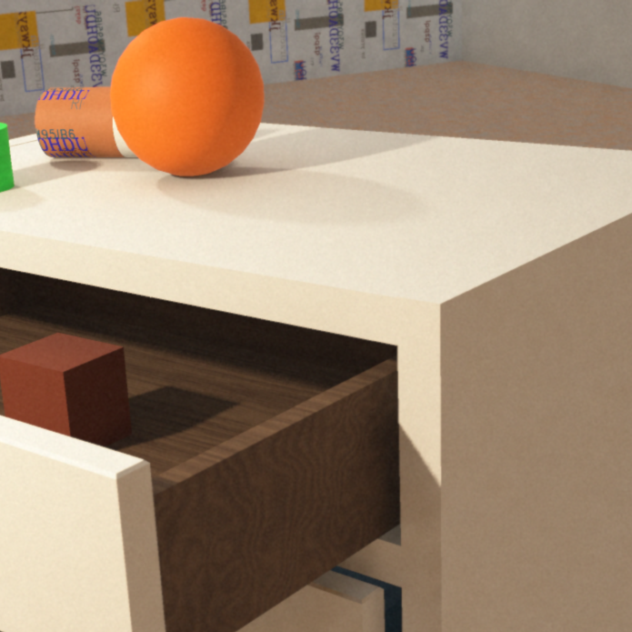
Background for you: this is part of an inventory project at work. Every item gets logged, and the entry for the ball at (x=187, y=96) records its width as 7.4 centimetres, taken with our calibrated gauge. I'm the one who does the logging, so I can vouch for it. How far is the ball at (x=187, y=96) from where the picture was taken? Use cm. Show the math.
Physical size = 7.4 cm (from the question)
Endpoints: (132, 41), (242, 151)
Size in the image = √((242 − 132)² + (151 − 41)²) = 156 px
Focal length ≈ 1320 px
Distance = focal length × physical size ÷ size in the image = 1320 × 7.4 ÷ 156 = 62.6 cm
